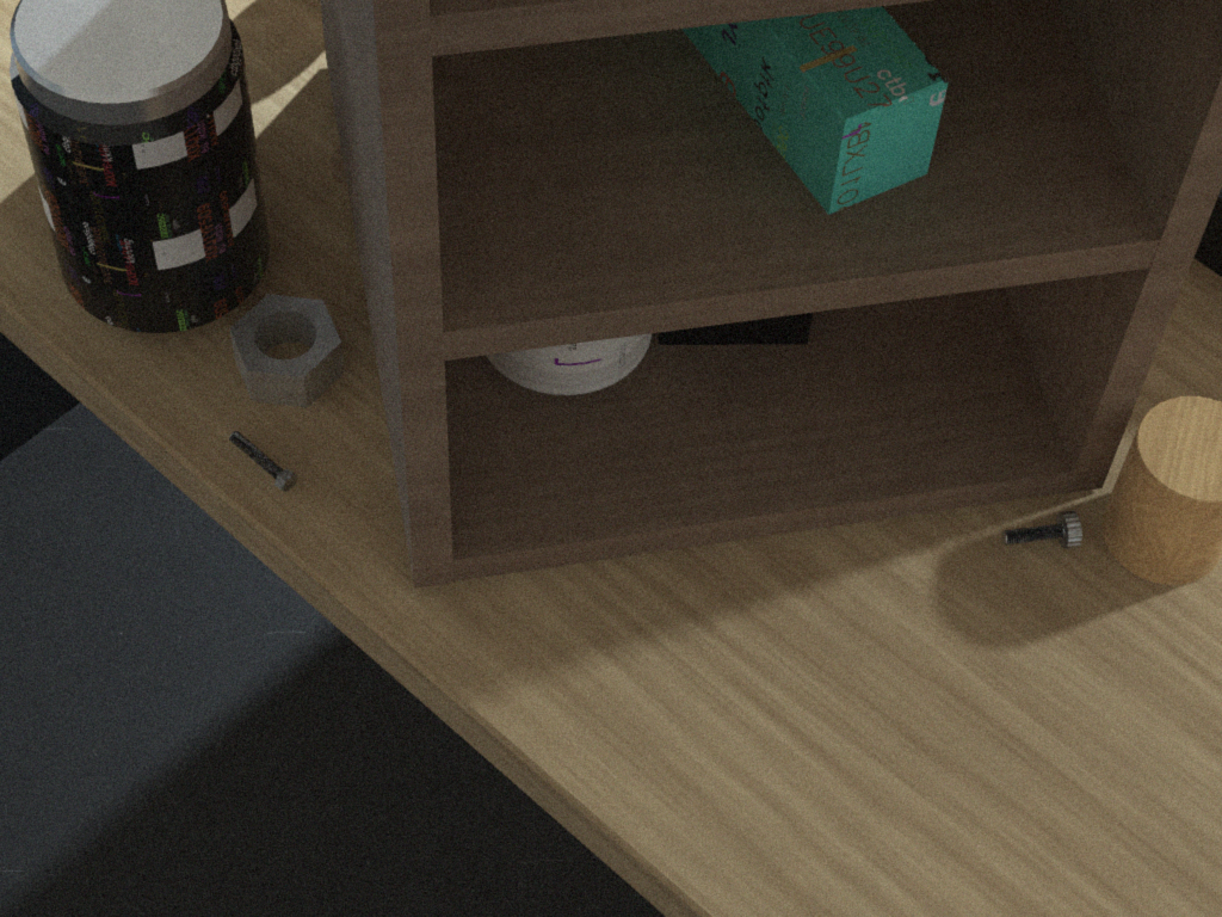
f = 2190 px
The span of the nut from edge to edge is 4 cm.
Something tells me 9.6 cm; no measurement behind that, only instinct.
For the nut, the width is 4 cm.
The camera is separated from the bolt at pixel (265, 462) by 84.2 cm.
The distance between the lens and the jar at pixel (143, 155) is 79.2 cm.
